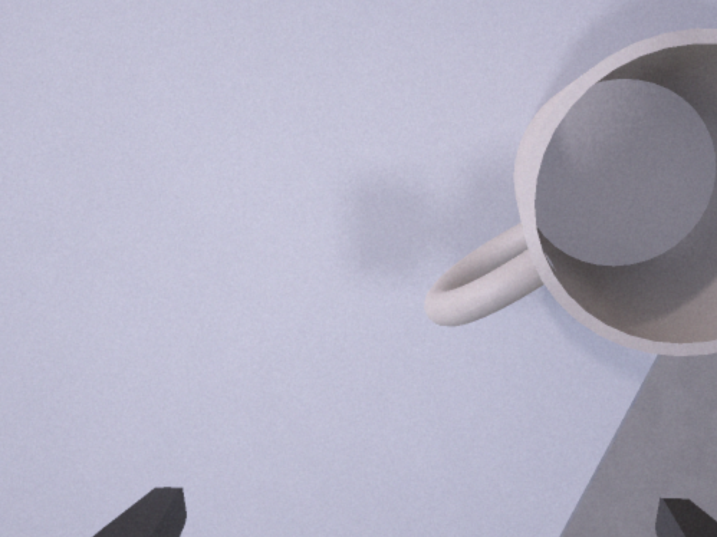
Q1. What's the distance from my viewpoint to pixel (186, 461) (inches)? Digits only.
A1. 11.3

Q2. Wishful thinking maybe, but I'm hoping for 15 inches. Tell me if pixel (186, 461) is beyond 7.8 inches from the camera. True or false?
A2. True

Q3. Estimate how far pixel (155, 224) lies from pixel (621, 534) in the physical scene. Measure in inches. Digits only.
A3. 37.5

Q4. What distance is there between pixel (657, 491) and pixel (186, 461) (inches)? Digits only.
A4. 34.4

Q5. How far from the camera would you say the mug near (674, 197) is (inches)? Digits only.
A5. 8.6

